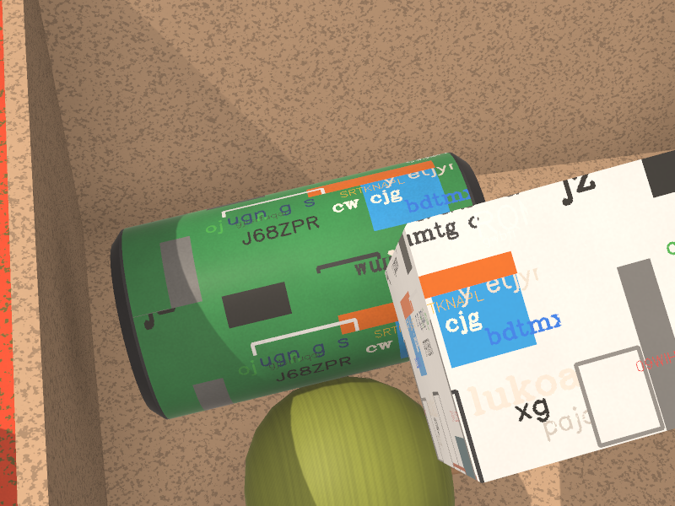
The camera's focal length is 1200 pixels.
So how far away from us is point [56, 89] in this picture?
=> The depth is 48.2 centimetres.
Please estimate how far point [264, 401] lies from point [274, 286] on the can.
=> Around 11.5 centimetres.
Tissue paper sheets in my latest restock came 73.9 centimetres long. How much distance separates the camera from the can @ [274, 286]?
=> It's roughly 37.4 centimetres from the lens.
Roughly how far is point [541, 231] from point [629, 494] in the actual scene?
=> I'd say 20.9 centimetres.
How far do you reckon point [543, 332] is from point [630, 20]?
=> Around 28.3 centimetres.
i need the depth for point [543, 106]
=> About 54.5 centimetres.
